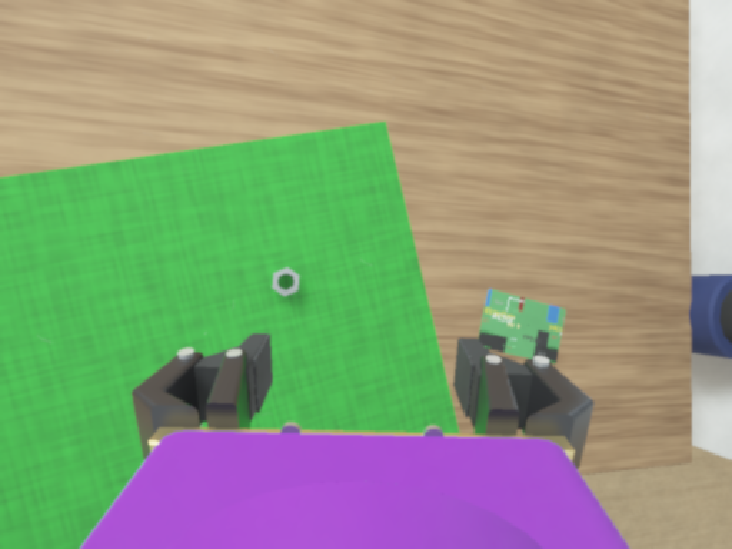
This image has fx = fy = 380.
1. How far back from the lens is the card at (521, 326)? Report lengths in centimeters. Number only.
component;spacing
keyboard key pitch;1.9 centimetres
35.2
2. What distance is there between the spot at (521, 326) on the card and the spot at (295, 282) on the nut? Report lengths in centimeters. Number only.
21.2
